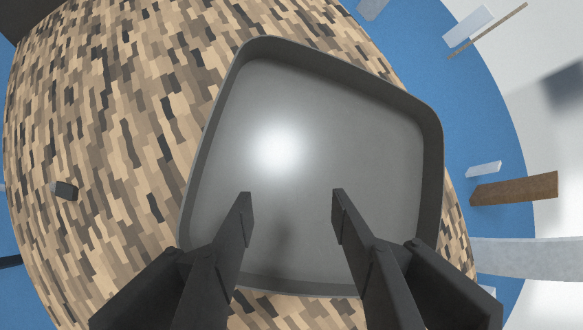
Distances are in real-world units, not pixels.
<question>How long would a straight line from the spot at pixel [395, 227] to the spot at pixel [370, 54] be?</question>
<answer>Approximately 24.1 centimeters</answer>
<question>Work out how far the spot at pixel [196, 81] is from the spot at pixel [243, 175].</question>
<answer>Approximately 11.5 centimeters</answer>
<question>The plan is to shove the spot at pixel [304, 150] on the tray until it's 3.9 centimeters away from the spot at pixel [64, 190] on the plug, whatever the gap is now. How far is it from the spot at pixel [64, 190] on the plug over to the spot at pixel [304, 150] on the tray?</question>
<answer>Approximately 26.7 centimeters</answer>
